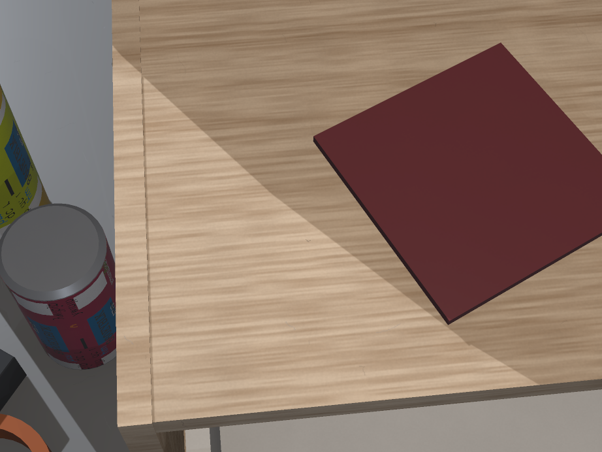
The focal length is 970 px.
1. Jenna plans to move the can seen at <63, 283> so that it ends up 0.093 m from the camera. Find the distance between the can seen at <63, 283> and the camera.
0.567 m
